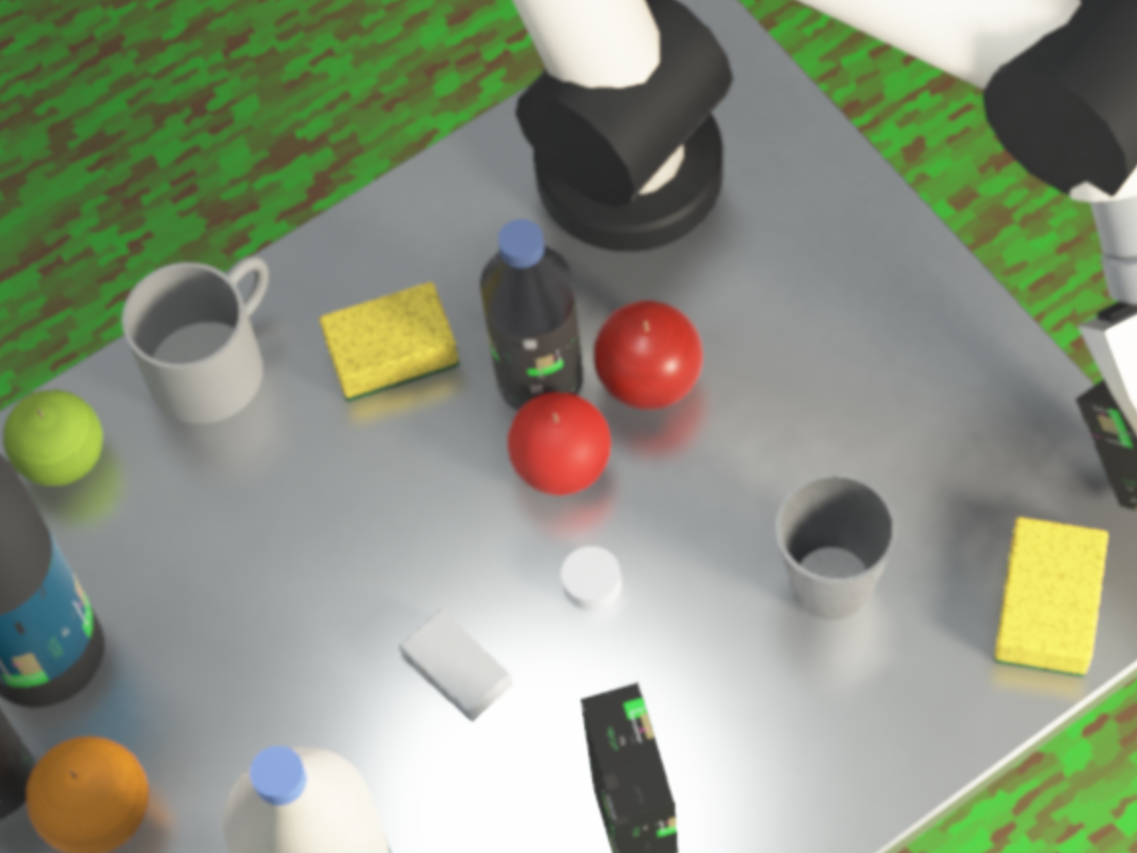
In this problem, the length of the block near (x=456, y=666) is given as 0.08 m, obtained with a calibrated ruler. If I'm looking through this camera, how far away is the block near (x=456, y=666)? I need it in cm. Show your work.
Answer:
Real span ≈ 8.0 cm (your figure)
Edges: (418, 627), (495, 704)
Apparent span = √((495 - 418)² + (704 - 627)²) = 109 px
Focal length ≈ 2610 px
Distance from the camera = focal length · real span / apparent span = 2610 · 8.0 / 109 = 191.6 cm
